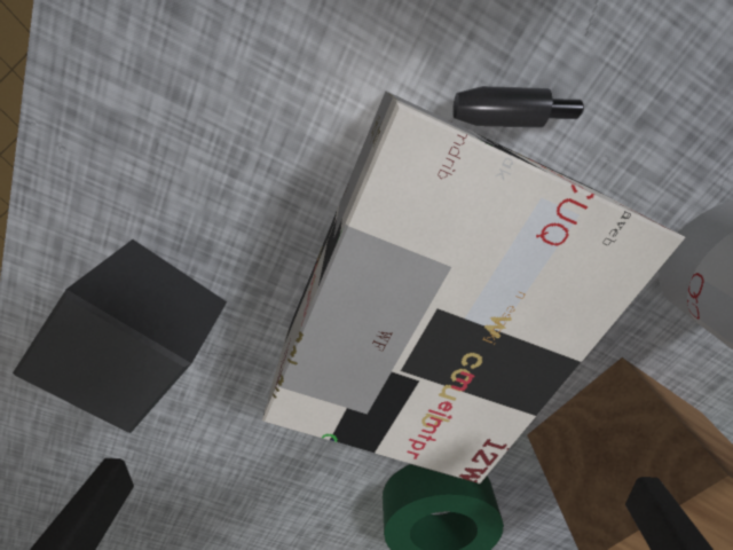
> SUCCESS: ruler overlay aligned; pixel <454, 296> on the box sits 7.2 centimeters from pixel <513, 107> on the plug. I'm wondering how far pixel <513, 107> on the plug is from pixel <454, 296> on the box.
7.2 centimeters
